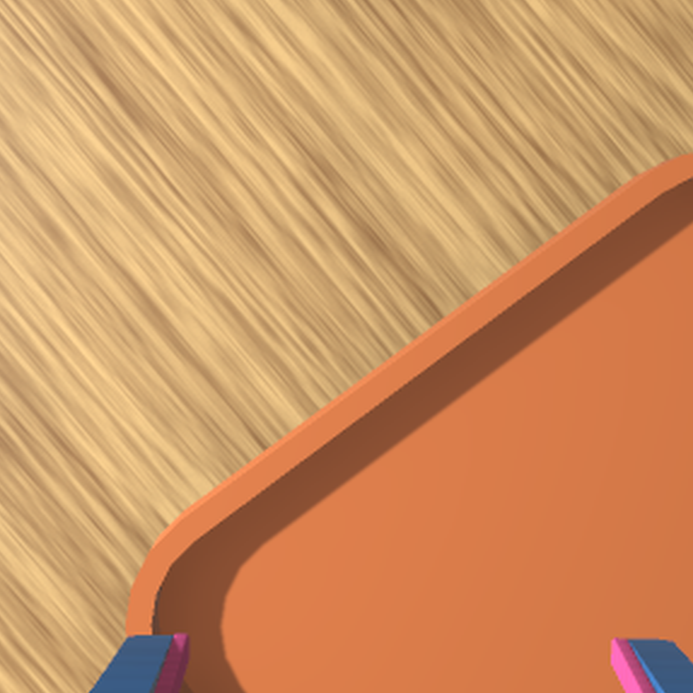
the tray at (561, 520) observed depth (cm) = 23
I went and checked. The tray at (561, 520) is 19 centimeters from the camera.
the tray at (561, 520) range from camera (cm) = 19
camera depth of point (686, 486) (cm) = 19
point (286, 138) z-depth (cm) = 18.3
